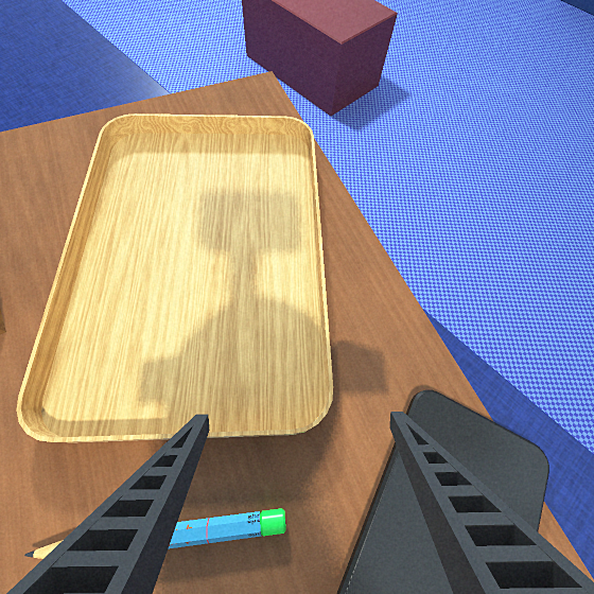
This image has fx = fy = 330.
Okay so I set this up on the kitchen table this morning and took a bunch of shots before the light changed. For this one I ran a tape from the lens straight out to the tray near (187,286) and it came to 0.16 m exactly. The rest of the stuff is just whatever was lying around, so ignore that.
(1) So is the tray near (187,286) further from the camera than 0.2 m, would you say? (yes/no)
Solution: No
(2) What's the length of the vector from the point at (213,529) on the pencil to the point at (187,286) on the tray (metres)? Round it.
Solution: 0.1 m
